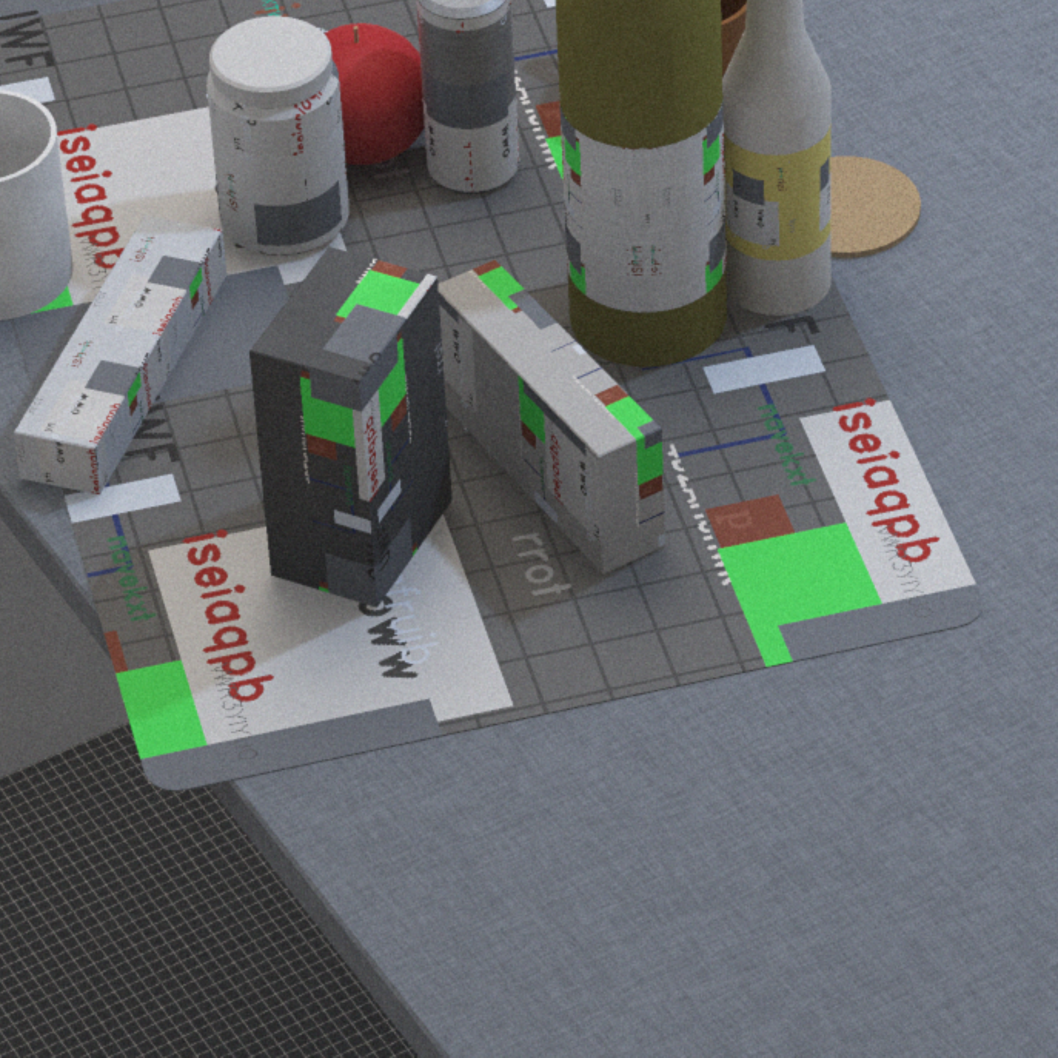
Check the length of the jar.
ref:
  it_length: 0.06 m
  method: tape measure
0.06 m.
